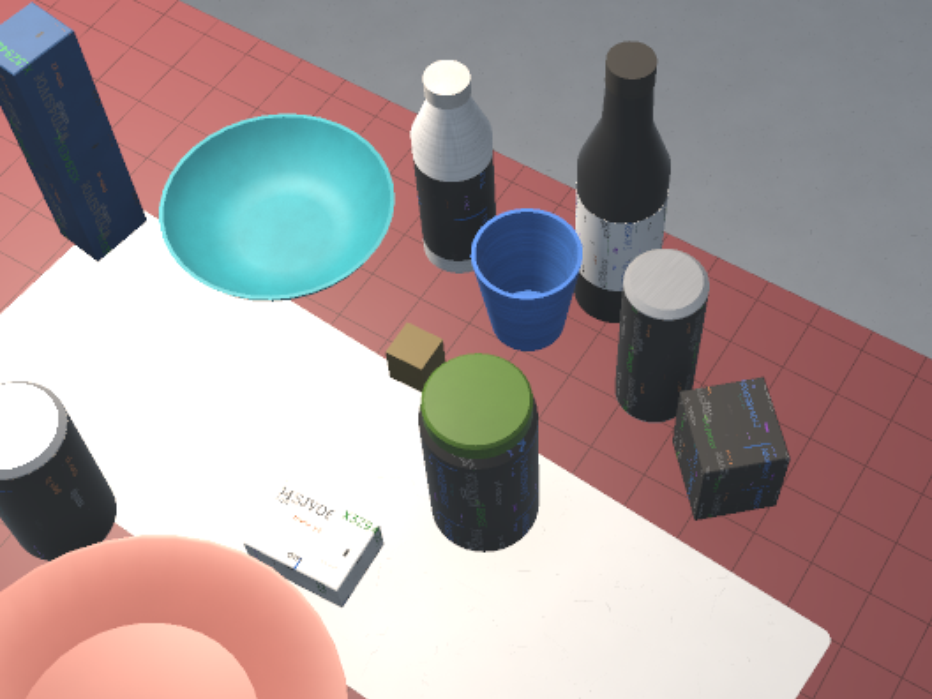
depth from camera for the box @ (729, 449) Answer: 0.907 m
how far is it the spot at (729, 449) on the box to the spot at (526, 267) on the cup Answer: 0.214 m
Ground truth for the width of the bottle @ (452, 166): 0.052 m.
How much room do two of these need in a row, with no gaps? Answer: 0.104 m
